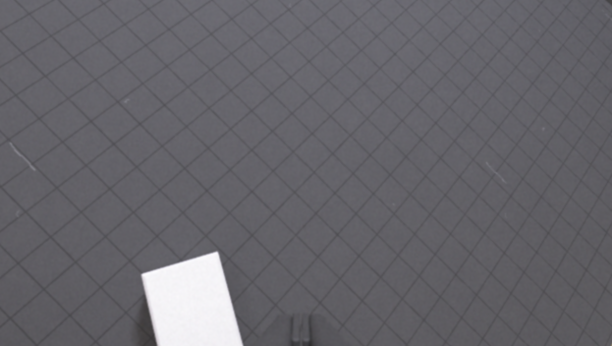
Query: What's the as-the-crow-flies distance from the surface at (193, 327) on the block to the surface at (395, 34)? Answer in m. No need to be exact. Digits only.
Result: 0.25
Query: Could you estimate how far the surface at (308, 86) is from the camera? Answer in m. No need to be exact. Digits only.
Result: 0.28
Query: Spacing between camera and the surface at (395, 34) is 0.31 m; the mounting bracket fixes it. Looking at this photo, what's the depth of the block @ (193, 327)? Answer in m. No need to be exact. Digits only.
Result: 0.19
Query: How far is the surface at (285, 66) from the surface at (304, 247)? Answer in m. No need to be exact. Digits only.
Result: 0.12
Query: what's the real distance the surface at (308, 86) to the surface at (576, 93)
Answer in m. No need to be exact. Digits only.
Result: 0.23
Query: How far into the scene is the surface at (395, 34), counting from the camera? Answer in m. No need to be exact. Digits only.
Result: 0.31
